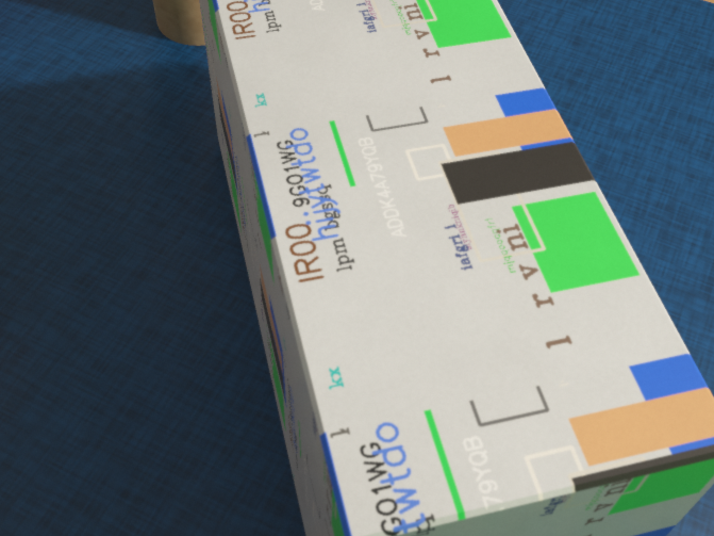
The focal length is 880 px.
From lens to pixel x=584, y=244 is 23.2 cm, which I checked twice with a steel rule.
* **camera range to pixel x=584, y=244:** 23.2 cm
